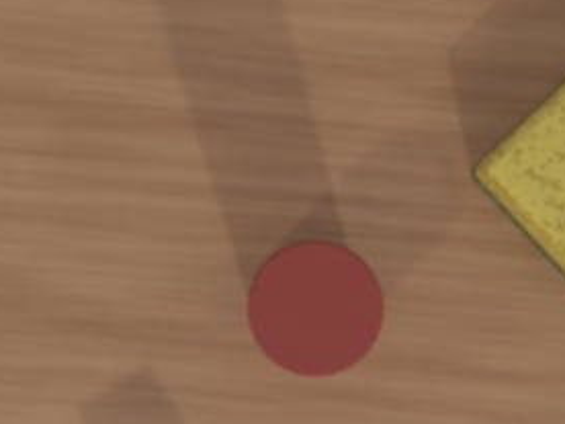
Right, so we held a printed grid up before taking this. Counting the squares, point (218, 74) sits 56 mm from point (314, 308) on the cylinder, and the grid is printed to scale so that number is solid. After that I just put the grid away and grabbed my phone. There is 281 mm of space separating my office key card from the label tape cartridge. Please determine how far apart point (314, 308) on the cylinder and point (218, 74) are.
In the real scene, point (314, 308) on the cylinder and point (218, 74) are separated by 56 mm, point to point.

